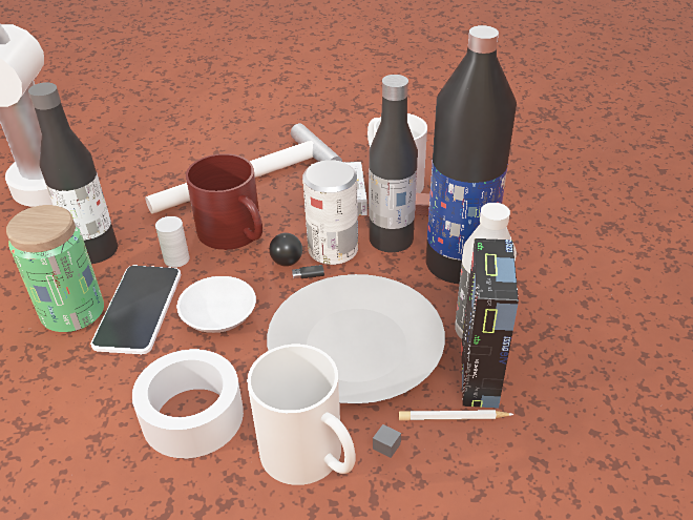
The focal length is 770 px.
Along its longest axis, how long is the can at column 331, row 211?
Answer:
roughly 132 millimetres
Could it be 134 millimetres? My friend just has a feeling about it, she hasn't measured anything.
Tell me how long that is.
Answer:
roughly 132 millimetres
